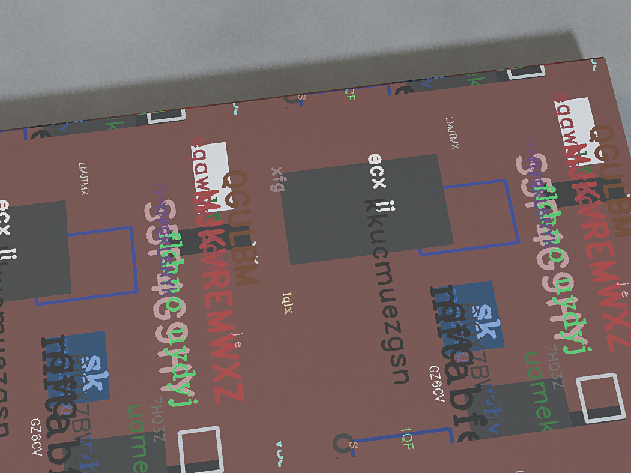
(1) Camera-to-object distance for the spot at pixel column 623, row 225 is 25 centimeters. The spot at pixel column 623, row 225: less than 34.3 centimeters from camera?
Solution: Yes
